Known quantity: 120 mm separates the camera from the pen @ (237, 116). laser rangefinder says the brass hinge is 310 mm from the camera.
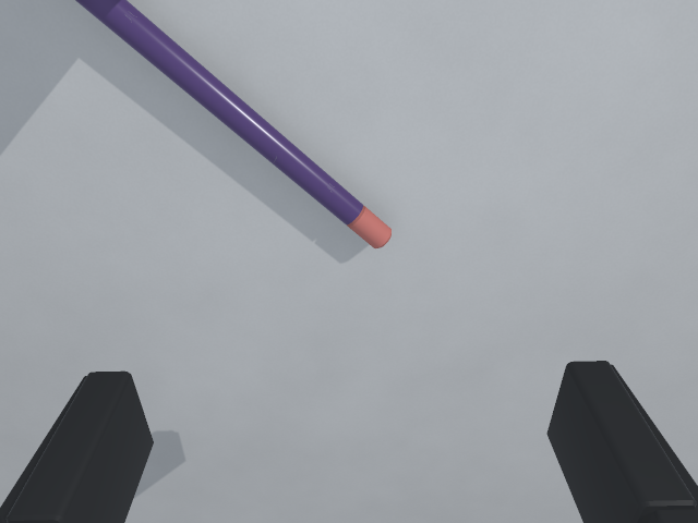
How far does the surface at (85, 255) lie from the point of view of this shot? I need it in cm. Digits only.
14.9
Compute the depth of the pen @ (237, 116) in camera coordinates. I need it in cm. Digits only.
12
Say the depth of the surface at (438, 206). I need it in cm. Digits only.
14
